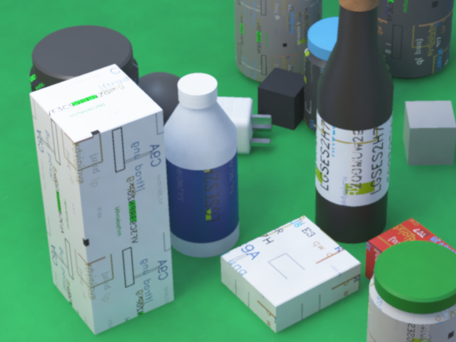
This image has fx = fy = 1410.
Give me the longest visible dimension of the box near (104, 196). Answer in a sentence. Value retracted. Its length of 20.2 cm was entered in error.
The overall length of the box near (104, 196) works out to 19.7 cm.
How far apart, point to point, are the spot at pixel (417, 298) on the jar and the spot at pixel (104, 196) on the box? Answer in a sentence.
The spot at pixel (417, 298) on the jar and the spot at pixel (104, 196) on the box are 23.4 cm apart.
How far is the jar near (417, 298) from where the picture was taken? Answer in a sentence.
The range from the camera to the jar near (417, 298) is 97 cm.
